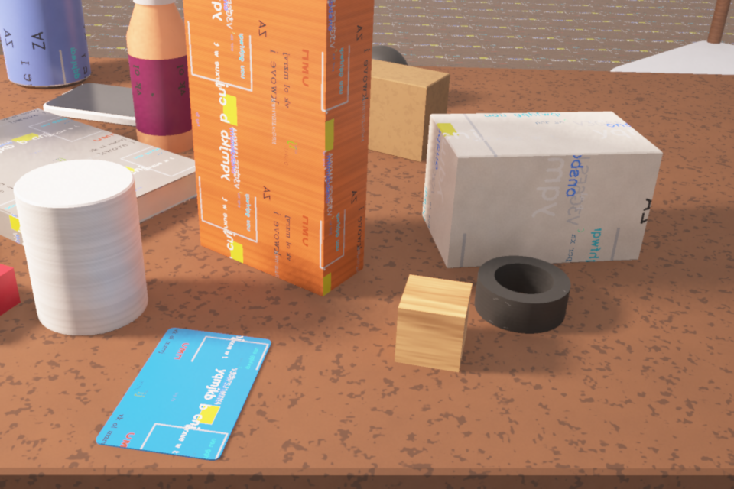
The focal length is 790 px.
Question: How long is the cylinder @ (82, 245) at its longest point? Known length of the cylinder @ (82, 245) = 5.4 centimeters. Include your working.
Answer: Real span = 5.4 cm (your figure)
So the length is 5.4 cm.
